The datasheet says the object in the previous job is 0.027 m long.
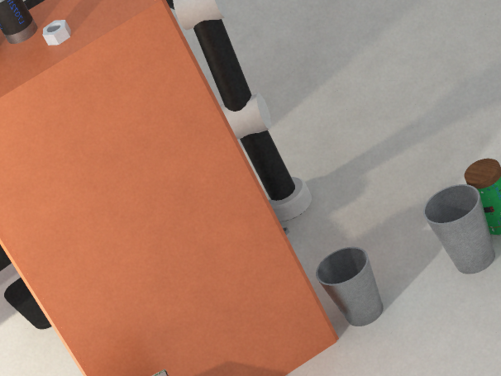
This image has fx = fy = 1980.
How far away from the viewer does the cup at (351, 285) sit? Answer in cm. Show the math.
Actual size ≈ 11.9 cm
Edge pixels: (333, 253), (376, 318)
Size in the image = √((376 − 333)² + (318 − 253)²) = 78 px
Depth = focal length × actual size / size in the image = 1980 × 11.9 / 78 = 302.1 cm
